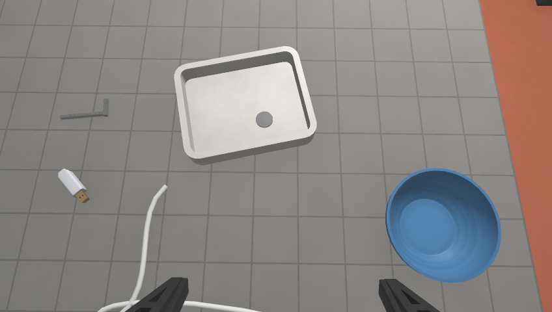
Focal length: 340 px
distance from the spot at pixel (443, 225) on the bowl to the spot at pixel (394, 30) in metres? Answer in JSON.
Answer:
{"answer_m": 0.263}
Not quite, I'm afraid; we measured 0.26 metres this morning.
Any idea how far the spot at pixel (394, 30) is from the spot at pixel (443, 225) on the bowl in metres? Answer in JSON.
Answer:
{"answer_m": 0.26}
